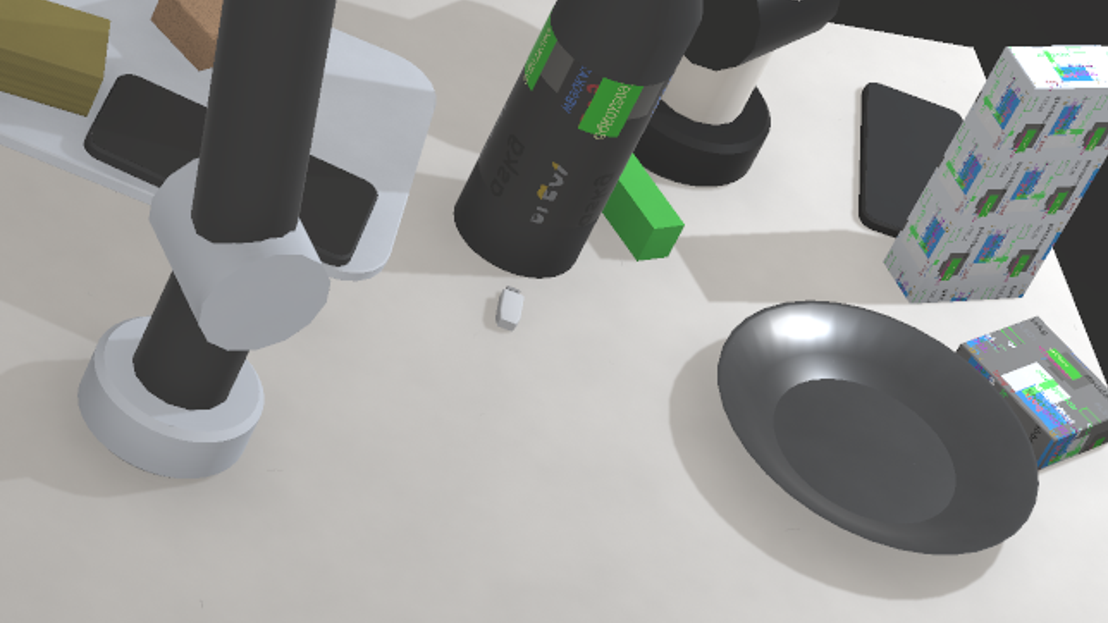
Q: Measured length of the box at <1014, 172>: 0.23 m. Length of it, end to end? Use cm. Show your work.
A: Real span = 23.0 cm (your figure)
So the length is 23.0 cm.
